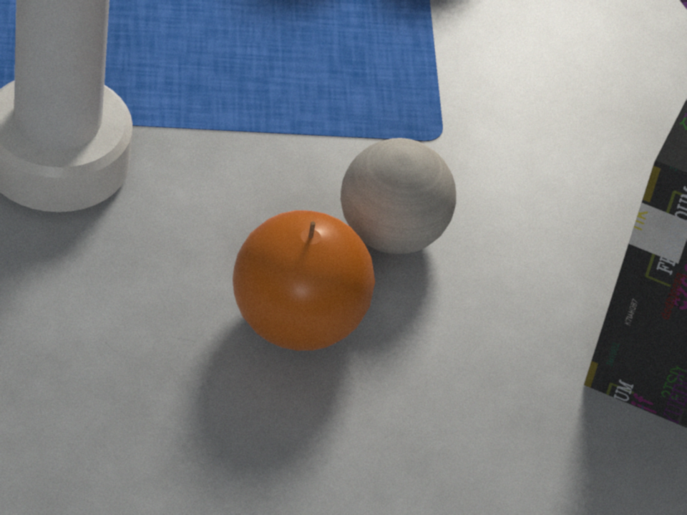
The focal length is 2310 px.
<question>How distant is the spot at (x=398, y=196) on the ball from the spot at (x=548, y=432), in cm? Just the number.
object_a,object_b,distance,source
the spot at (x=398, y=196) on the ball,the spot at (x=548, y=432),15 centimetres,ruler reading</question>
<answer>15</answer>
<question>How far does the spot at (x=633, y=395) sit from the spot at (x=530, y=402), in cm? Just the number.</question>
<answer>5.5</answer>
